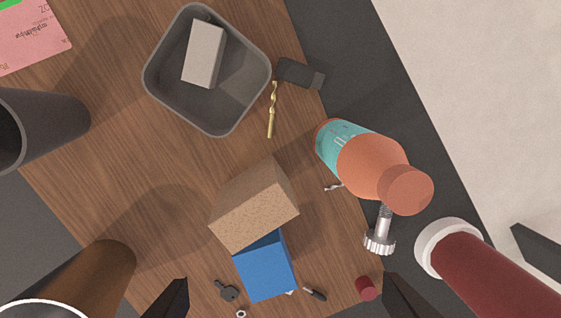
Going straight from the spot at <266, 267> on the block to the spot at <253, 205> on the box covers 4 inches.
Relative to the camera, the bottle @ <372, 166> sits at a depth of 7 inches.
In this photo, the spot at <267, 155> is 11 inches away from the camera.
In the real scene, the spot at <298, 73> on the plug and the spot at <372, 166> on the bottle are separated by 5 inches, point to point.
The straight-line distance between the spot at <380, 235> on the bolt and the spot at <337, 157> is 6 inches.
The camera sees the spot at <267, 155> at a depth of 11 inches.
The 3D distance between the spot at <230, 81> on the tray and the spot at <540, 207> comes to 69 inches.
